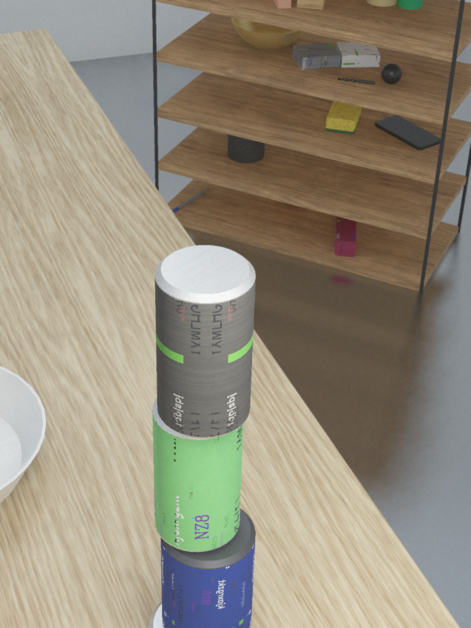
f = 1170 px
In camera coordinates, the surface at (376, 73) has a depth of 2.453 m.
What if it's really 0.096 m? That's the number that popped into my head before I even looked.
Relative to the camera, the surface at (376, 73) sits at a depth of 2.453 m.
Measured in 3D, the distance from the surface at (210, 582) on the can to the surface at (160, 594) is 0.164 m.
